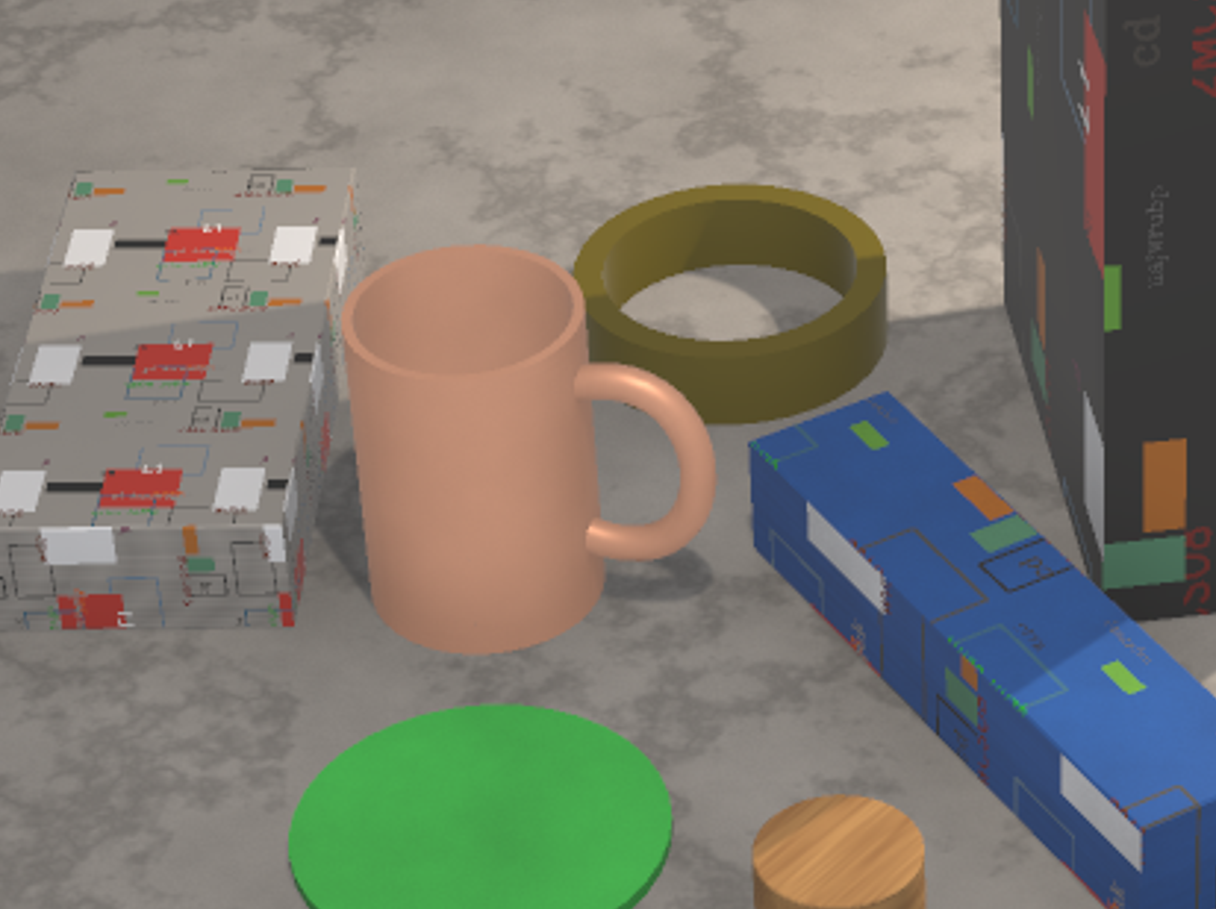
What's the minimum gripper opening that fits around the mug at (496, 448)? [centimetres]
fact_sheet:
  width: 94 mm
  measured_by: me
9.4 cm
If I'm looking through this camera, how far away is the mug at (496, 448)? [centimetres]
119.4 cm
